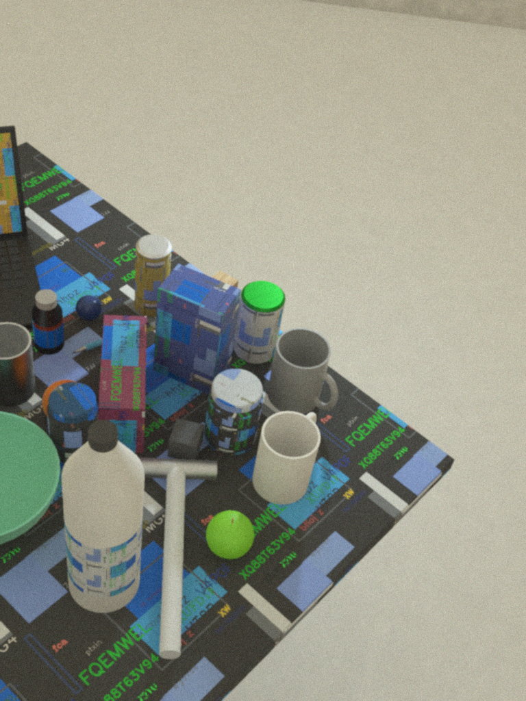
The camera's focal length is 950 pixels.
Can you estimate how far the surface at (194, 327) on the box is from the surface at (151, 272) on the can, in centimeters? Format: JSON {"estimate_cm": 15.2}
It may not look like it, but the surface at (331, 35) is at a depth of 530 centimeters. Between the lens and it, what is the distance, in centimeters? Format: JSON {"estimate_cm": 530}
